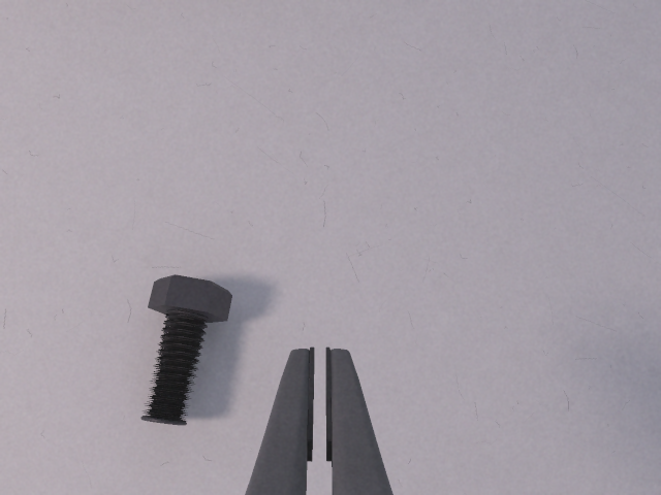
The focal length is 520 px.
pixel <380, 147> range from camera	0.3m
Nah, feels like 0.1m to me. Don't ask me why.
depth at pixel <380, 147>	0.3m
